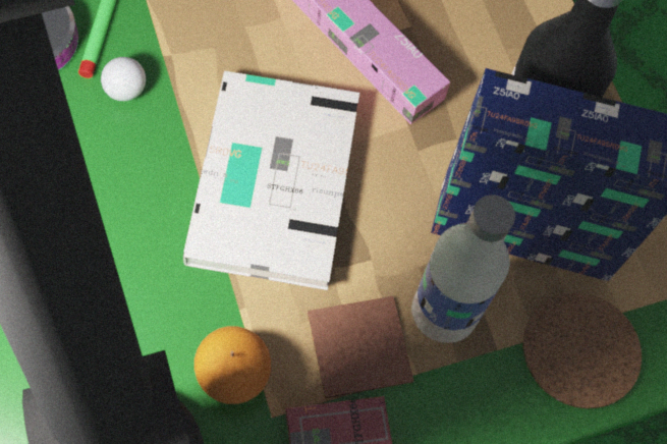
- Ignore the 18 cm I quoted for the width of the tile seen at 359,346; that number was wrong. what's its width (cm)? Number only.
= 7.8
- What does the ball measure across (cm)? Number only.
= 4.2
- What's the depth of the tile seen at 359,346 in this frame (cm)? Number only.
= 100.2
